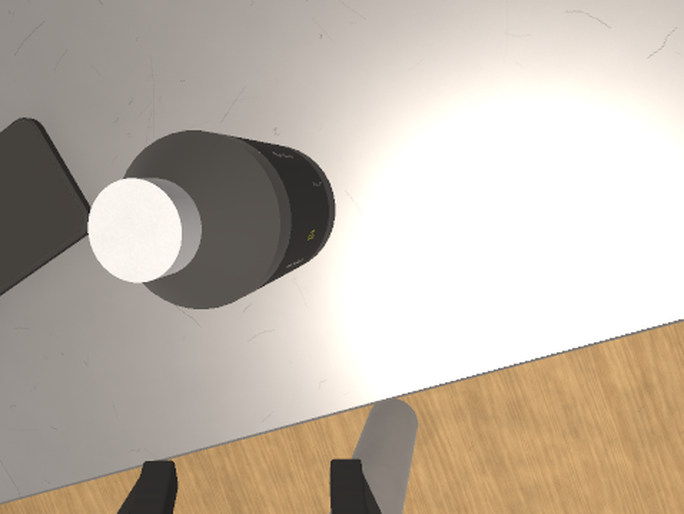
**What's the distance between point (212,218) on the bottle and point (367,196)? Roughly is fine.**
12 centimeters

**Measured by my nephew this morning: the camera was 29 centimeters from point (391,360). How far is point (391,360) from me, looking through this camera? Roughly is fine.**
29 centimeters

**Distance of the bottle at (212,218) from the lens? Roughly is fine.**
18 centimeters

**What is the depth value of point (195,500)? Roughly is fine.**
117 centimeters

